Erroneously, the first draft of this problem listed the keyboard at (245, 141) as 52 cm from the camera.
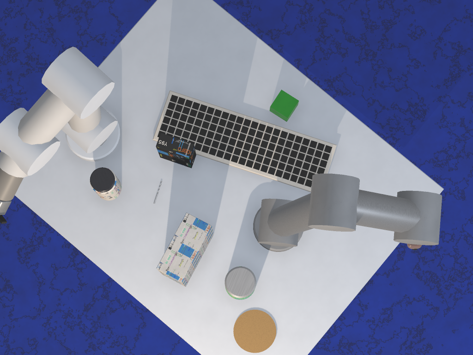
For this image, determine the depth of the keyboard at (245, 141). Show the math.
Physical size ≈ 13.0 cm
Endpoints: (236, 167), (252, 117)
Apparent size = √((252 - 236)² + (167 - 117)²) = 52 px
Focal length ≈ 1170 px
Distance from the camera = focal length × physical size / apparent size = 1170 × 13.0 / 52 = 292.5 cm
